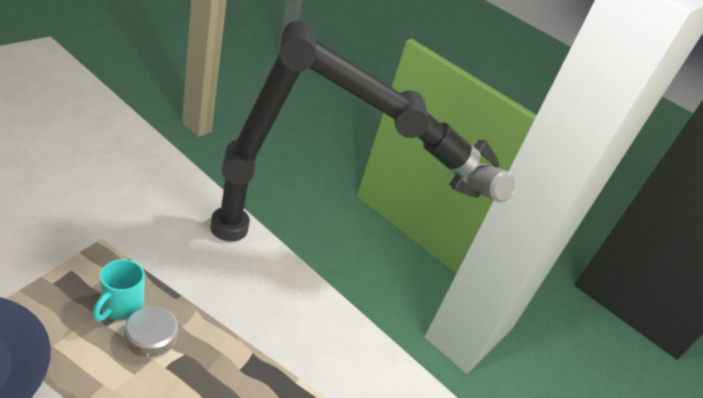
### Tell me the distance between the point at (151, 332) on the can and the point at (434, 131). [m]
around 0.596 m

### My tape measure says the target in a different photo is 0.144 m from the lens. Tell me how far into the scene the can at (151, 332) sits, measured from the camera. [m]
around 1.028 m

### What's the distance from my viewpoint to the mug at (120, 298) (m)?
around 1.036 m

